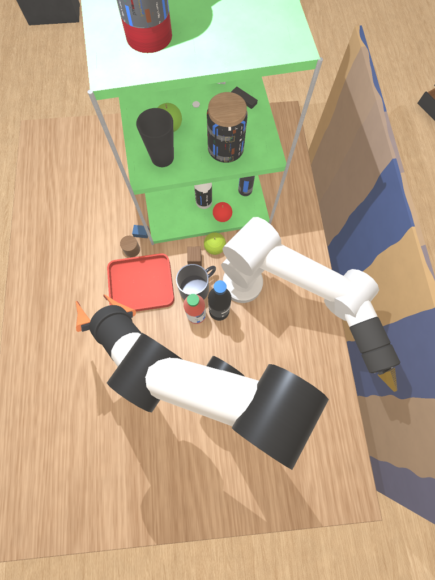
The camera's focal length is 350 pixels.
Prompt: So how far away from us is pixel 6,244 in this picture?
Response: Looks like 183.3 cm.

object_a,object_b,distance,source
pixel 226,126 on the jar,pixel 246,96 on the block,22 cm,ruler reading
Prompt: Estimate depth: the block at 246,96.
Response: Depth: 87.7 cm.

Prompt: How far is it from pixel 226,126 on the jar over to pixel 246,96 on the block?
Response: 22 cm

